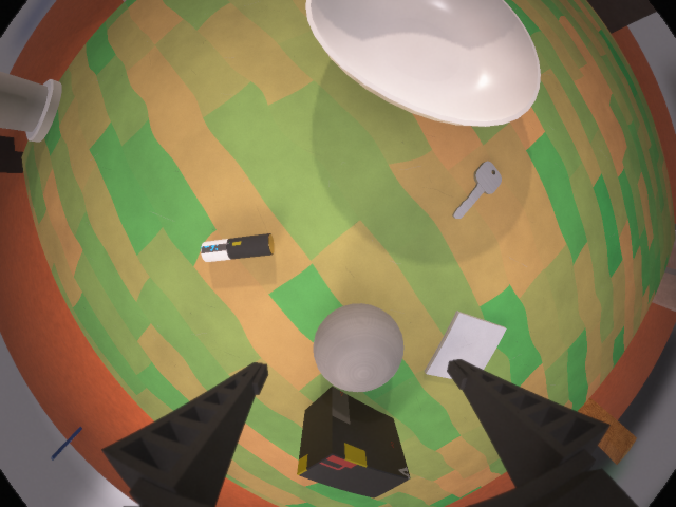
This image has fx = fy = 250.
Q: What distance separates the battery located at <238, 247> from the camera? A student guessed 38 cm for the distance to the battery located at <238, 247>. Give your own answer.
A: The depth is 15.1 cm.
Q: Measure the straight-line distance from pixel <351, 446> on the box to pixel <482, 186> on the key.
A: Somewhere around 20.4 cm.
